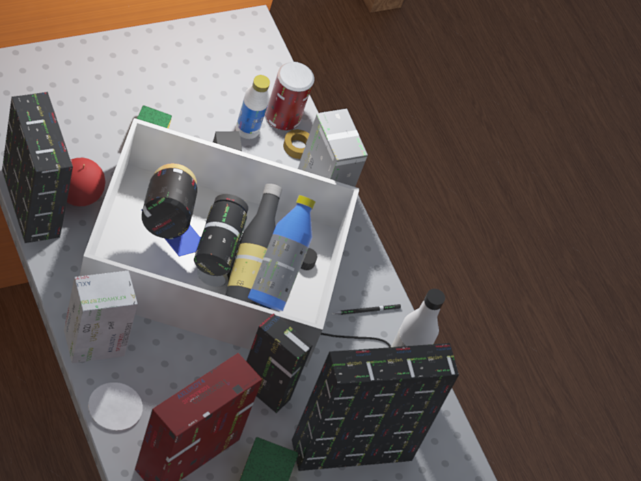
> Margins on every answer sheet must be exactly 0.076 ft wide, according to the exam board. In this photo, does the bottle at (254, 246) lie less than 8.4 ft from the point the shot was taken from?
Nope
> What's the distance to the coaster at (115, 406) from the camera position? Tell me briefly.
About 9.6 ft from the camera.
